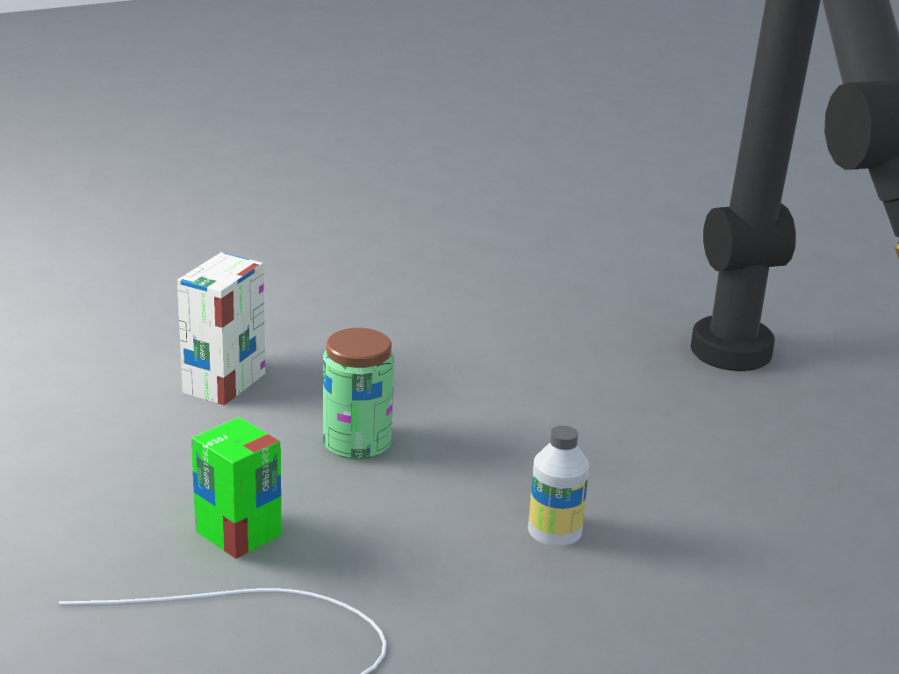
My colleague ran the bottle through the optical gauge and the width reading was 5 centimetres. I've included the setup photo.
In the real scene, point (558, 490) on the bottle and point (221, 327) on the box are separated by 41 centimetres, point to point.
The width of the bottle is 5 centimetres.
